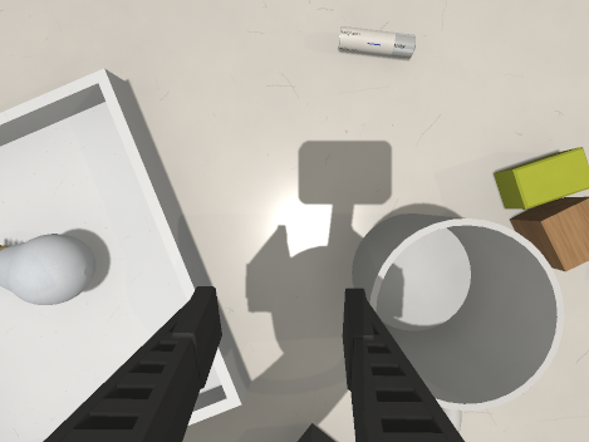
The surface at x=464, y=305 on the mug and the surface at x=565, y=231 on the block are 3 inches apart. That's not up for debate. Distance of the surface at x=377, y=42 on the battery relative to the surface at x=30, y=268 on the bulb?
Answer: 9.9 inches
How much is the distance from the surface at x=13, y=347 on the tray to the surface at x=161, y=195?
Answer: 6.3 inches
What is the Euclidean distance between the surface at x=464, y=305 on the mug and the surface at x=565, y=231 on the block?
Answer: 3 inches
